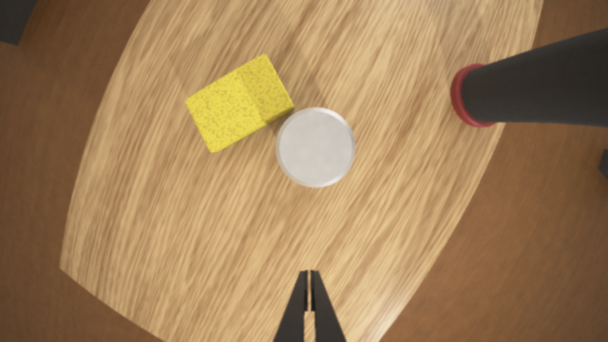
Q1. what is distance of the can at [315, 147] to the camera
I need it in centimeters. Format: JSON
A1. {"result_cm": 26.8}

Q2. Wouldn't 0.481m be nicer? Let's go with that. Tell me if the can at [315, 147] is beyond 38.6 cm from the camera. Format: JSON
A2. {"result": false}

